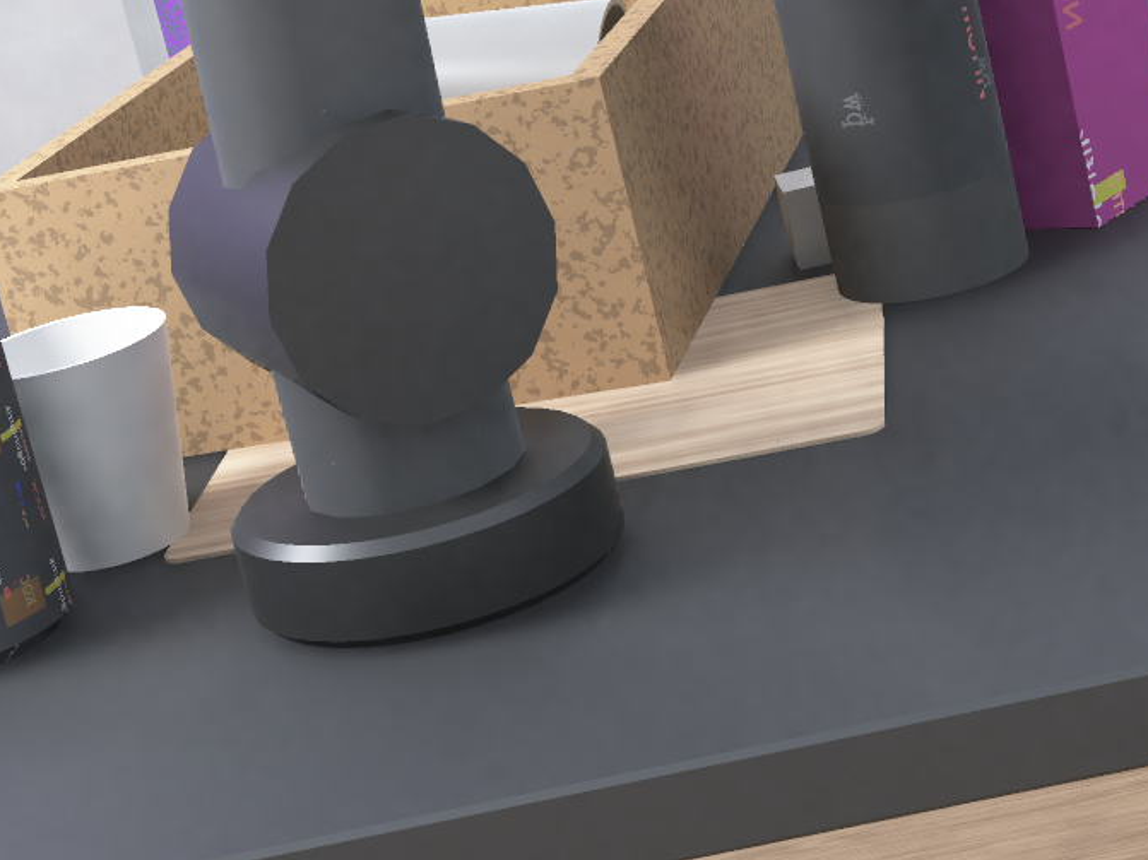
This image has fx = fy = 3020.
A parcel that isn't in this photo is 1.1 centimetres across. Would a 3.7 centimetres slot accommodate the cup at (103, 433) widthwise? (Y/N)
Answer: N
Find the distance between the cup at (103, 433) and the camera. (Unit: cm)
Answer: 107 centimetres
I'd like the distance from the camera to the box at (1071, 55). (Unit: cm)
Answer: 118.7 centimetres
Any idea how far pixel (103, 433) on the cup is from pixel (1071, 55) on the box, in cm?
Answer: 41.3 centimetres
